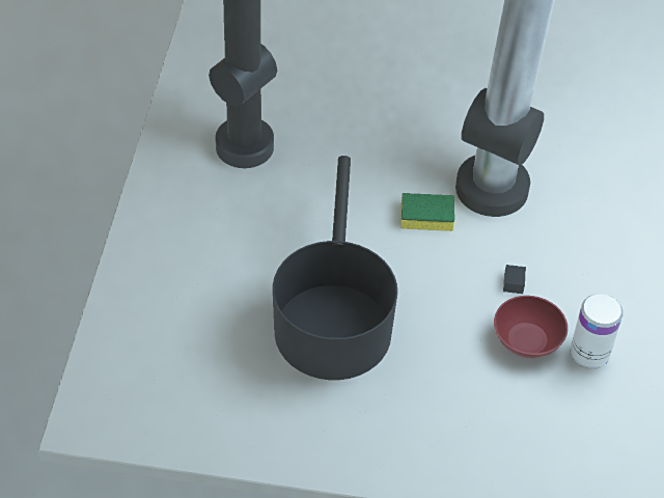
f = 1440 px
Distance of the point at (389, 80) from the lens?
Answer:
2.76 meters.
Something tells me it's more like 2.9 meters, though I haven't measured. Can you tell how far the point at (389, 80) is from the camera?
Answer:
2.76 meters.
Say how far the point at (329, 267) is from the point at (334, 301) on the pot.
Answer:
0.06 meters.
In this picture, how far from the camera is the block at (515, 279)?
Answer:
2.43 meters.
